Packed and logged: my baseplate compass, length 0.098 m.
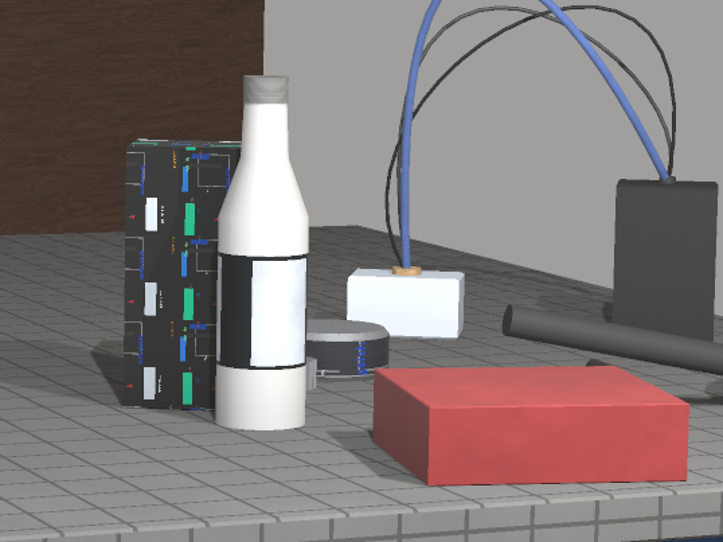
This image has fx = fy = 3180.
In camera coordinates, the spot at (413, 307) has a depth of 2.53 m.
